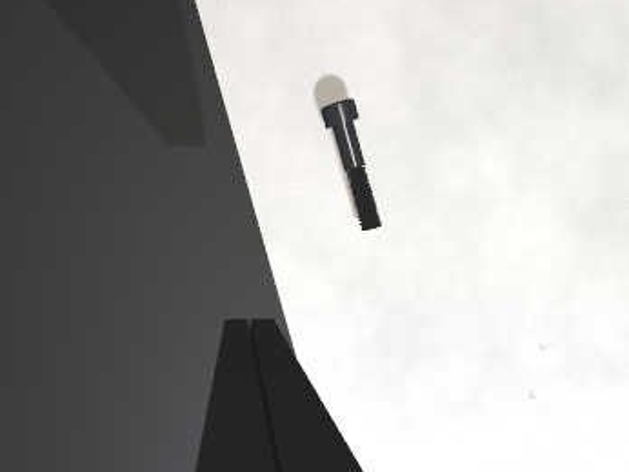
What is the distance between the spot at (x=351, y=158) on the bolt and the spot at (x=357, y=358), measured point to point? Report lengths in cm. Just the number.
8
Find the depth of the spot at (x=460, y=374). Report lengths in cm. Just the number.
21.3
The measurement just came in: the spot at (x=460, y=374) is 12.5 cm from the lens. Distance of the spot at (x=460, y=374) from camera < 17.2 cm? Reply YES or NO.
YES
